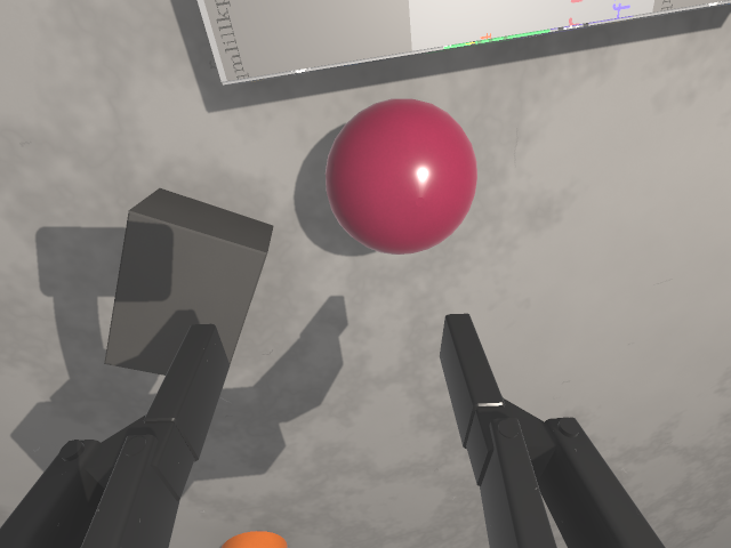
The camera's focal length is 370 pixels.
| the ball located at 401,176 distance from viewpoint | 5.2 inches |
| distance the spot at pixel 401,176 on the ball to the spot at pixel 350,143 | 1 inch |
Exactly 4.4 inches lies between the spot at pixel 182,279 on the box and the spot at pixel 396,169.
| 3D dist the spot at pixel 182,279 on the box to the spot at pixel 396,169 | 4.4 inches |
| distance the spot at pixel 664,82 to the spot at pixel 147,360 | 12.4 inches |
